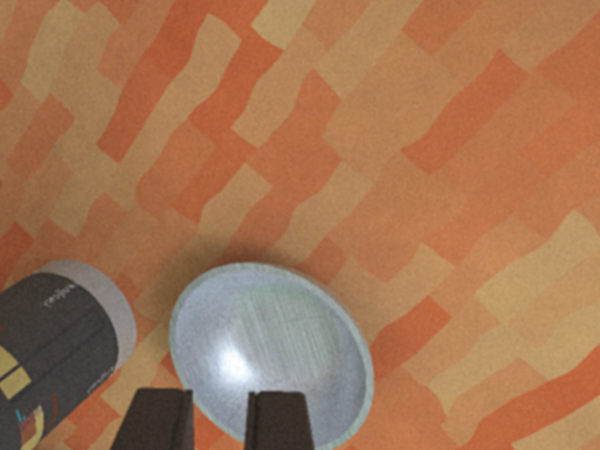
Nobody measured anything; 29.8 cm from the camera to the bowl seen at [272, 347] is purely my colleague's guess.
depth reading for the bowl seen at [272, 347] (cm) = 30.9
